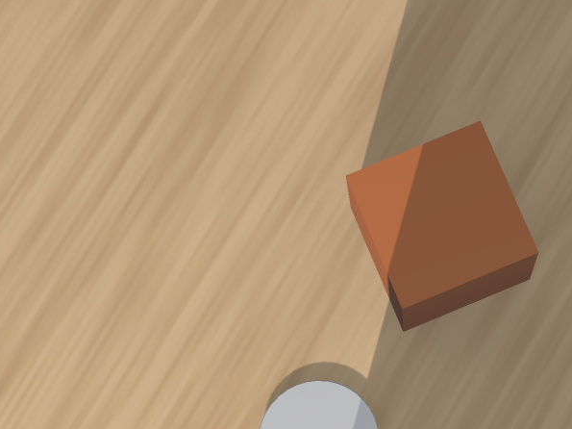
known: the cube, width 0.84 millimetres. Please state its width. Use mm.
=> 0.84 millimetres can't be right. It looks like about 31 millimetres.
